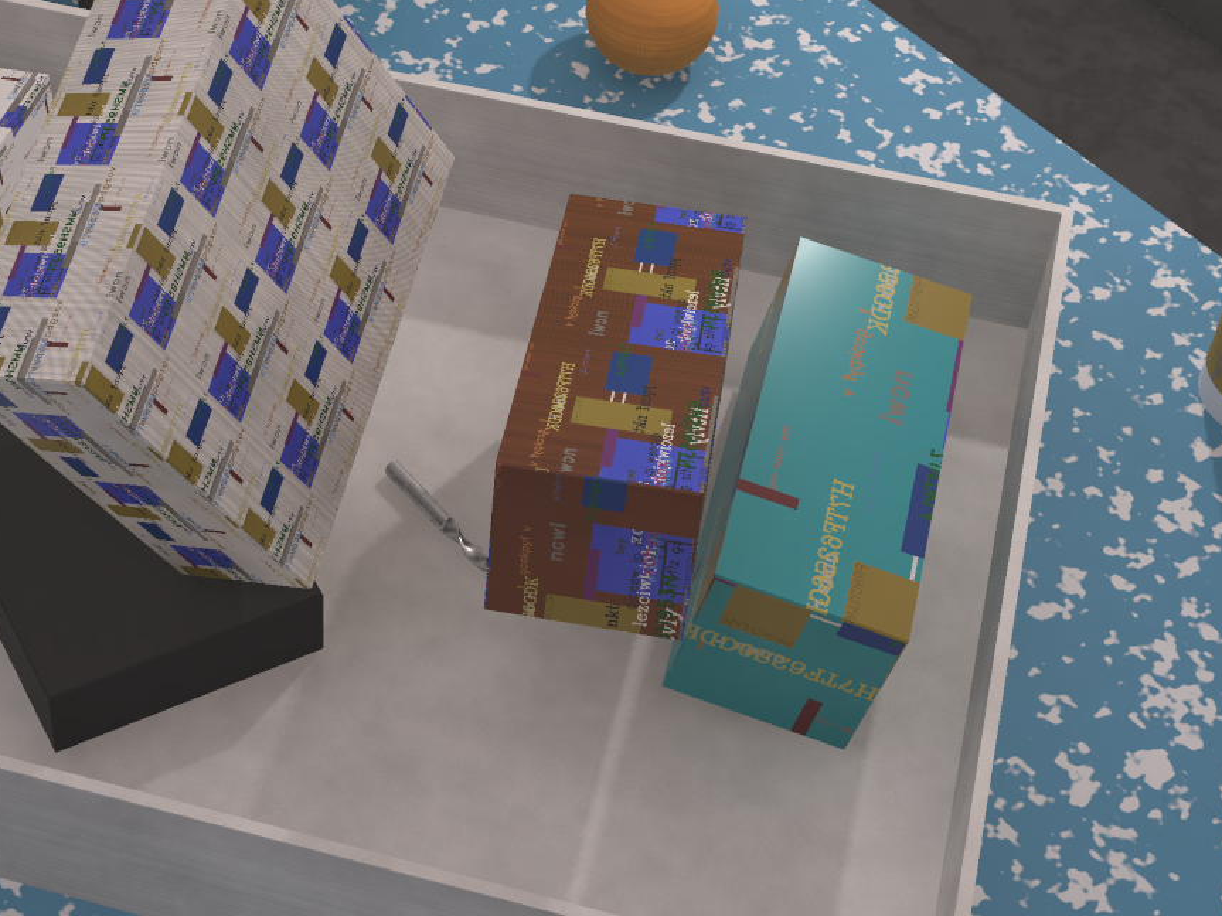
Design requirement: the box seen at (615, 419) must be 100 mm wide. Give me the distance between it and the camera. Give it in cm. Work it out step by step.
Physical span: about 7.4 cm
Endpoints: (513, 397), (716, 429)
Span in the image = sqrt((716 - 513)^2 + (429 - 397)^2) = 206 px
Focal length: about 2530 px
Depth = focal length * physical span / span in the image = 2530 * 7.4 / 206 = 90.9 cm
